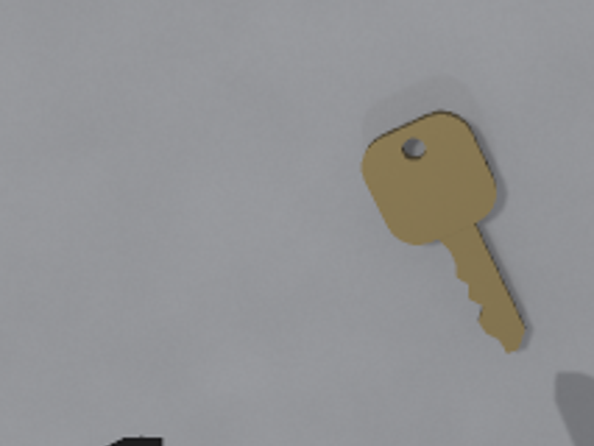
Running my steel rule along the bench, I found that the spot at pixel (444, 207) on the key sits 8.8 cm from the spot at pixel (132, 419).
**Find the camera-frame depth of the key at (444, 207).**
about 26.1 cm

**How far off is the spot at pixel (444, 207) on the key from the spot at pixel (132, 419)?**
8.8 cm

